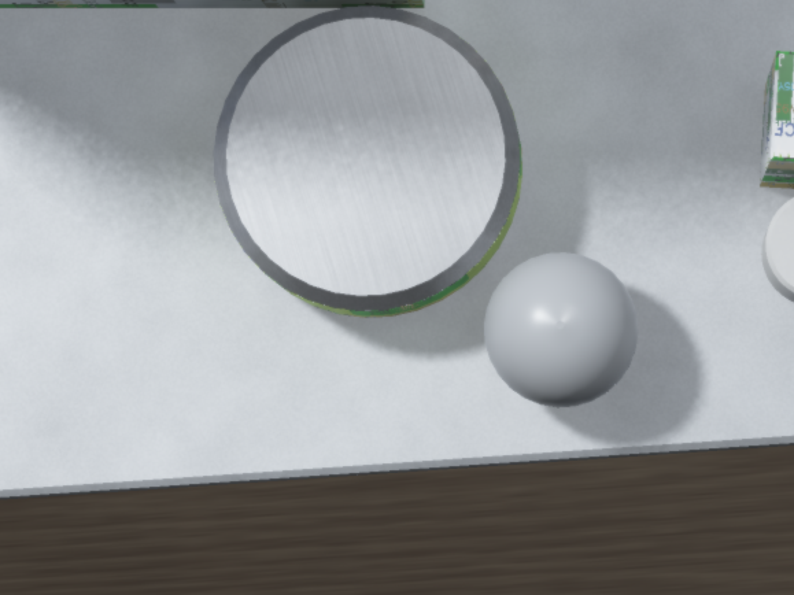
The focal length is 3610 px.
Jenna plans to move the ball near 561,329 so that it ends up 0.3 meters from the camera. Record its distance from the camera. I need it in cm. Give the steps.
Actual size ≈ 4.2 cm
Edges: (484, 329), (636, 329)
Apparent size = 636 - 484 = 152 px
Depth = focal length · actual size / apparent size = 3610 · 4.2 / 152 = 99.8 cm
